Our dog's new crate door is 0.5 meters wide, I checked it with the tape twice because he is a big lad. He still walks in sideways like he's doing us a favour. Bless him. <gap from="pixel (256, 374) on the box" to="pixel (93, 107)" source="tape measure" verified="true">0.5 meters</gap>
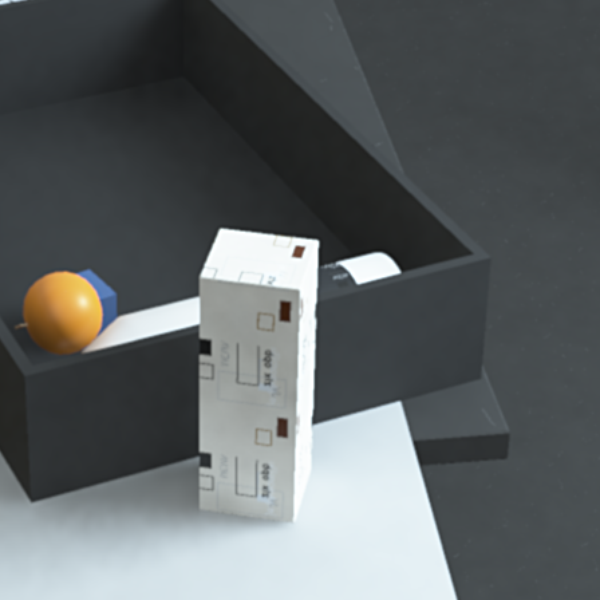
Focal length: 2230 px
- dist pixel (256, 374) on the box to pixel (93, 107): 0.5 meters
